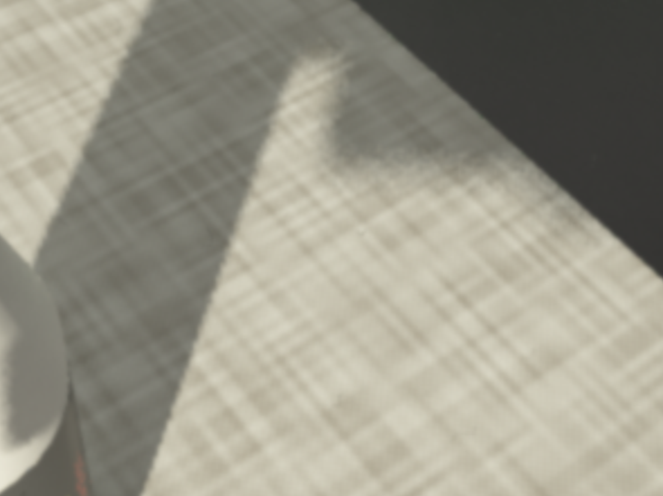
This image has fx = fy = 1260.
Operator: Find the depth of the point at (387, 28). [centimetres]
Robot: 133.3 cm
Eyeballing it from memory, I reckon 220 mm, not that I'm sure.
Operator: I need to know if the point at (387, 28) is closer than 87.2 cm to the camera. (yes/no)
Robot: No
